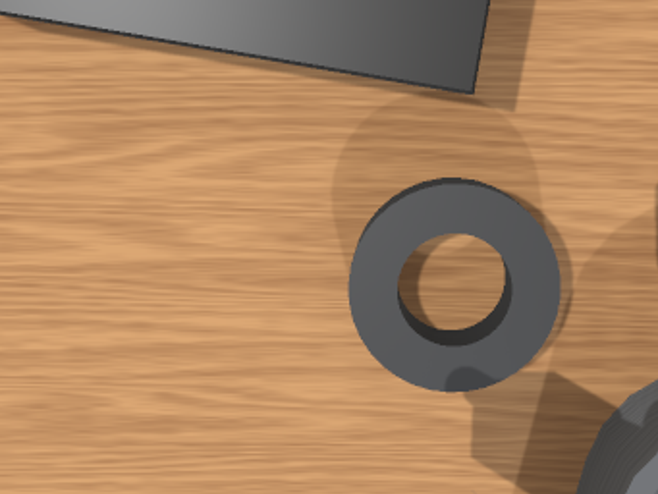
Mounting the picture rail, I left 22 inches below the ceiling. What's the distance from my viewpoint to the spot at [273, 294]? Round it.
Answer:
11 inches
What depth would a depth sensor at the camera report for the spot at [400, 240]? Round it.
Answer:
11 inches
